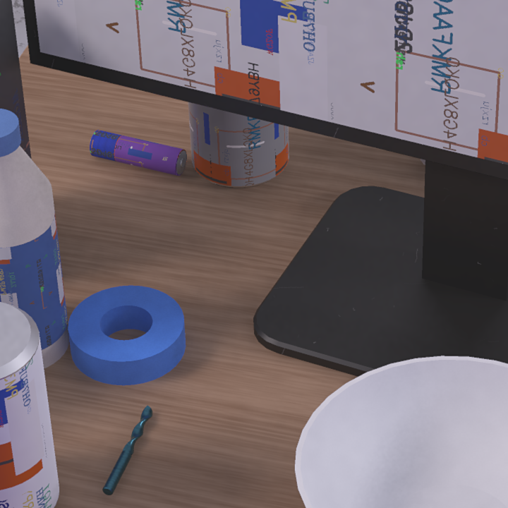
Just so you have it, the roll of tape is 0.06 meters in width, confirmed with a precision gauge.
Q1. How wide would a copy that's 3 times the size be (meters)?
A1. 0.18 meters

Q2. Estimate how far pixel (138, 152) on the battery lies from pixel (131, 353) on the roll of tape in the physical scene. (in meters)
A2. about 0.18 meters

